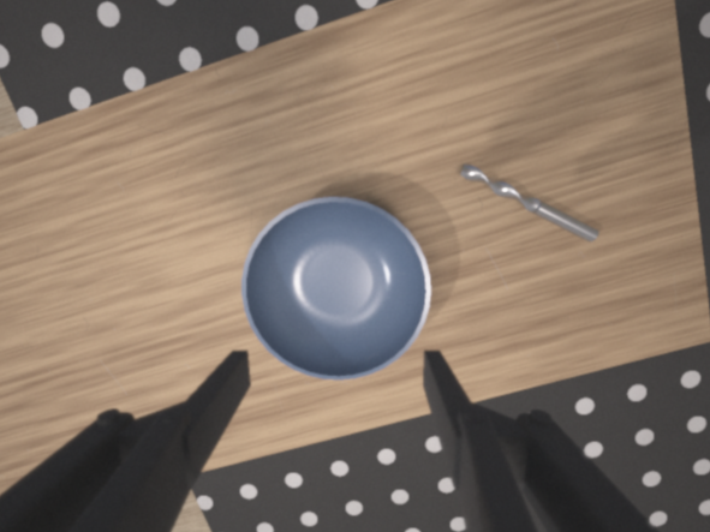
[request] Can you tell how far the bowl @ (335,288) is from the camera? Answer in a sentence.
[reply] The distance between the lens and the bowl @ (335,288) is 27.4 cm.
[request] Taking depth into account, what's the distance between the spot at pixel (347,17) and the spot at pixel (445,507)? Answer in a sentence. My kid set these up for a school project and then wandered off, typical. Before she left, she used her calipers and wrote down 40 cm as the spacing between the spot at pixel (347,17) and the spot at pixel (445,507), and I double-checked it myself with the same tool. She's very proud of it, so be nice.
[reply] A straight line from the spot at pixel (347,17) to the spot at pixel (445,507) would be 40 cm long.
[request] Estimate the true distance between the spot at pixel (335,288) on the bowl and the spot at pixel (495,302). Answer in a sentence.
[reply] The spot at pixel (335,288) on the bowl and the spot at pixel (495,302) are 12.5 cm apart.
